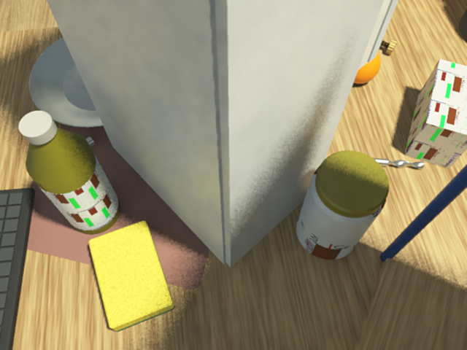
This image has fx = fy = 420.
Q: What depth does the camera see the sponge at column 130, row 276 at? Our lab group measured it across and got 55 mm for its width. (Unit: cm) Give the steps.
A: Actual size = 5.5 cm (as stated)
Edges: (99, 286), (160, 266)
Apparent size = √((160 − 99)² + (286 − 266)²) = 64 px
Depth = focal length × actual size / apparent size = 420 × 5.5 / 64 = 36.1 cm
